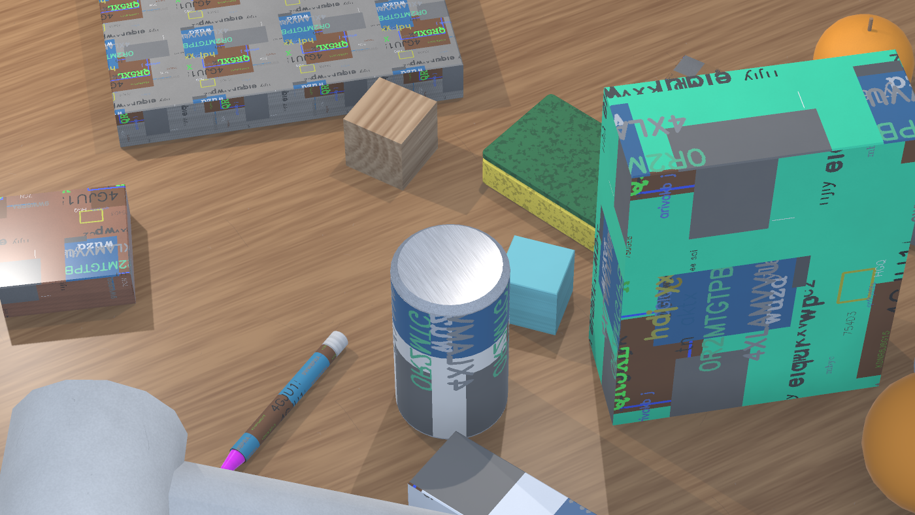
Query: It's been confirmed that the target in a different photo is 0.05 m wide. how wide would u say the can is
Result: Roughly 0.06 m.
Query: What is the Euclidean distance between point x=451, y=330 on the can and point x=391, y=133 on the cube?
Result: ~0.22 m
